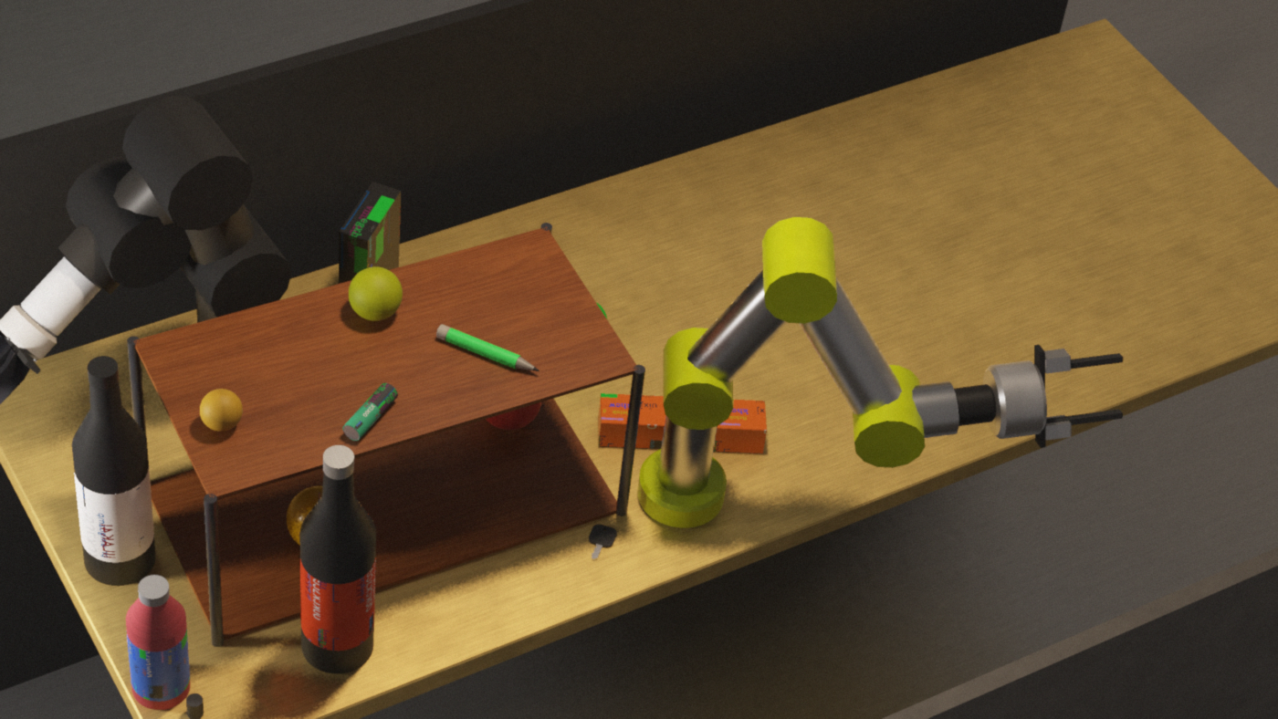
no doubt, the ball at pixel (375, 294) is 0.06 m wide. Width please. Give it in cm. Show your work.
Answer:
True size = 6.0 cm, as given
Answer: 6.0 cm
